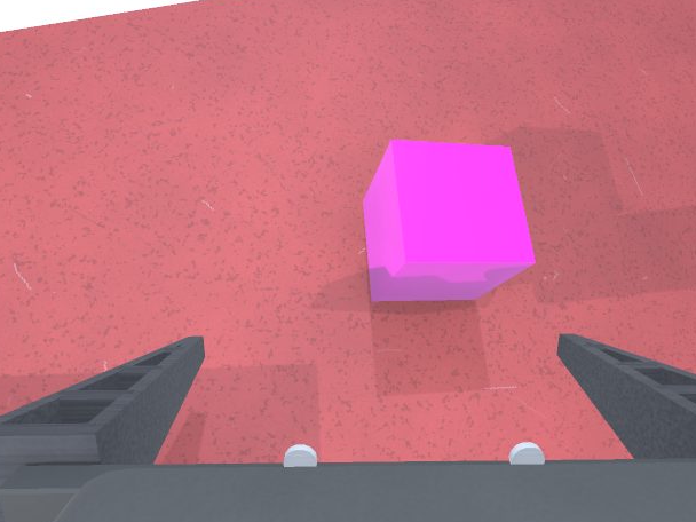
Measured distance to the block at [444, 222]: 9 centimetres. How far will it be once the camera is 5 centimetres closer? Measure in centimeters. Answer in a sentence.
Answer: It works out to 4 centimetres.
